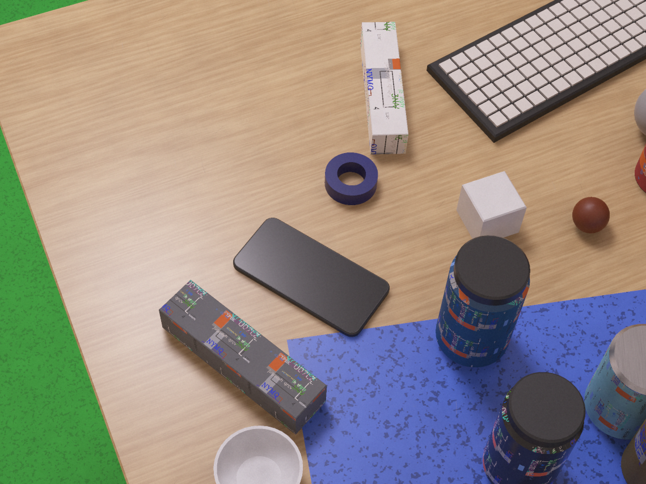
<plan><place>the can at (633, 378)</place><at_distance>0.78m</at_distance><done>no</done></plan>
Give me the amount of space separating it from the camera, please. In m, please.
1.002m

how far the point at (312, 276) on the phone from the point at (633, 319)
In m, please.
0.34m

